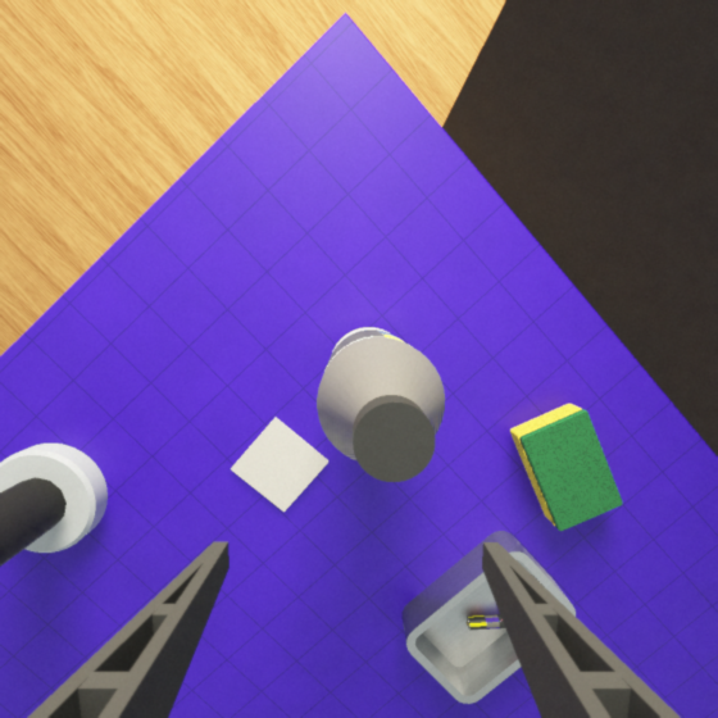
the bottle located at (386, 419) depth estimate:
5.8 inches.
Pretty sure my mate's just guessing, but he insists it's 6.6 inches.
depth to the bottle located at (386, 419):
5.8 inches.
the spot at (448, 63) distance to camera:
43.4 inches.
